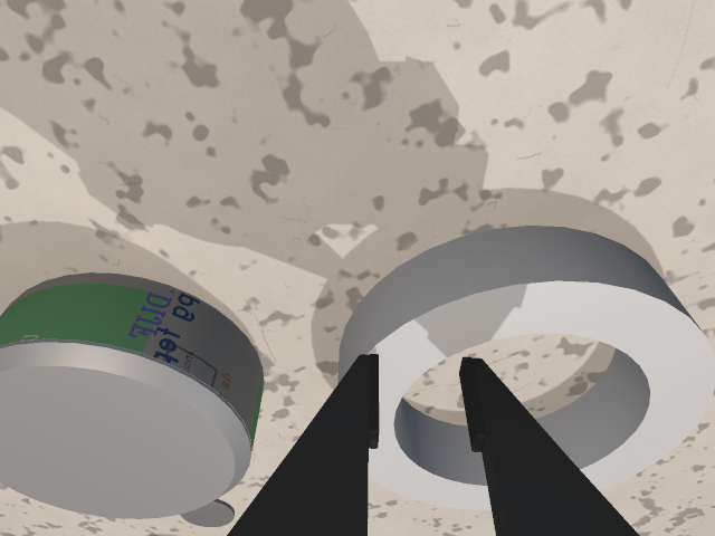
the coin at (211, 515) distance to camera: 9 inches.
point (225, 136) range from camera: 5 inches.
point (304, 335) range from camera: 6 inches.
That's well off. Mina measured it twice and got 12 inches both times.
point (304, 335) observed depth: 12 inches.
